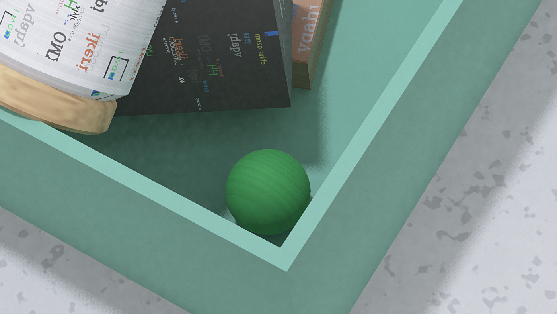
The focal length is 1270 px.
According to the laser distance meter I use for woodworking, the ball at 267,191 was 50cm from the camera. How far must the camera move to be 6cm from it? It works out to 44cm.
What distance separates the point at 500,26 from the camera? It's 52.3cm away.
